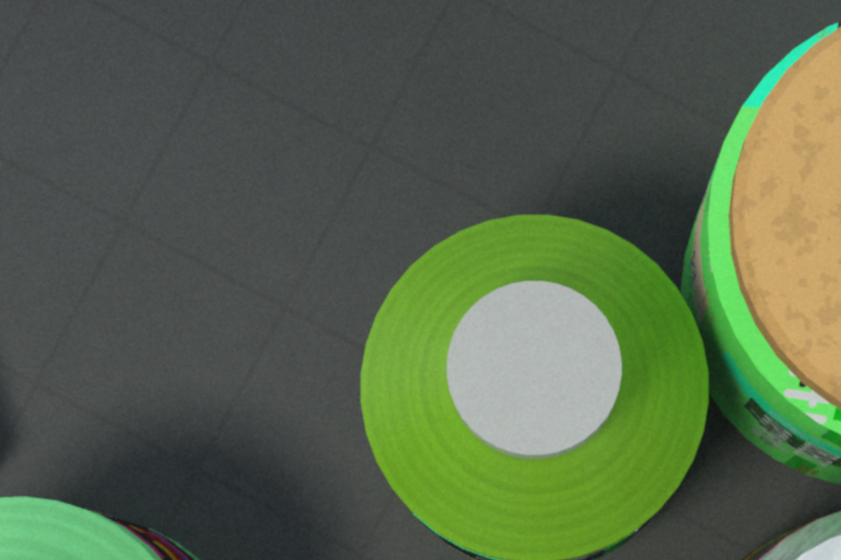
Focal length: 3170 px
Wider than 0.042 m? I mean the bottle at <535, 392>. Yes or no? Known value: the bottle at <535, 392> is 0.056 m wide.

Yes

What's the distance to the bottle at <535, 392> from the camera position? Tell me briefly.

The bottle at <535, 392> is at a depth of 0.477 m.

